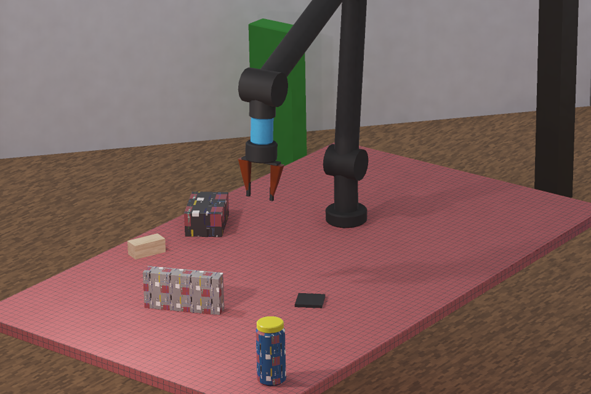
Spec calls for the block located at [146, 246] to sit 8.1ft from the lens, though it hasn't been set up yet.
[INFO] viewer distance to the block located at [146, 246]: 17.4ft
